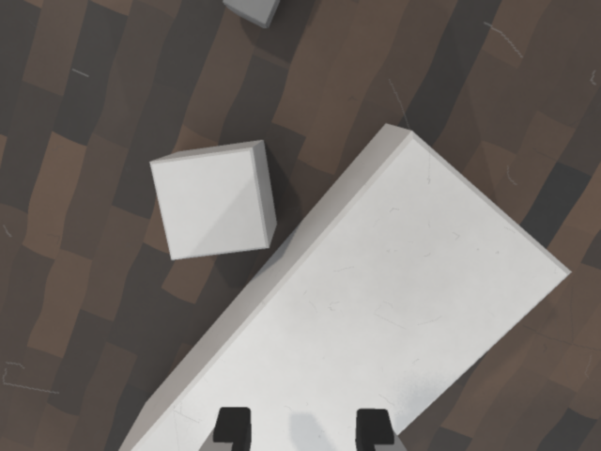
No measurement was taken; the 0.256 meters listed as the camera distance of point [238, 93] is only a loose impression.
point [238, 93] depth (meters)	0.165
